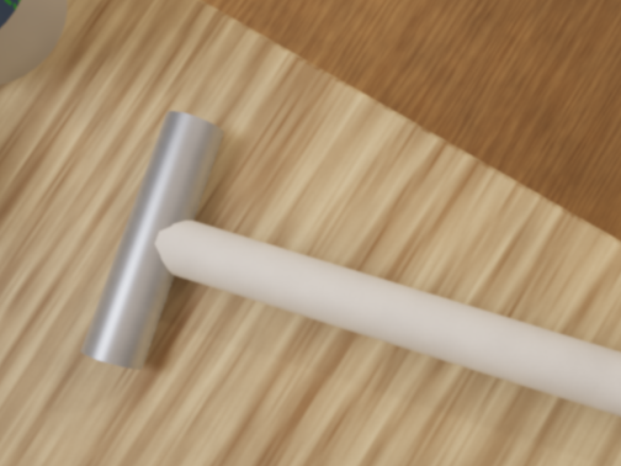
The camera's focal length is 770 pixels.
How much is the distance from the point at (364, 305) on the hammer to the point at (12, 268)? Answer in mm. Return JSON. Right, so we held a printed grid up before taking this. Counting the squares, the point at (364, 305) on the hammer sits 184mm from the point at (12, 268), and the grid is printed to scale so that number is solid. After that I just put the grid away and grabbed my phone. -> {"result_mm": 184}
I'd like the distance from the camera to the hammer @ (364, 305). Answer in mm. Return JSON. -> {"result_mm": 351}
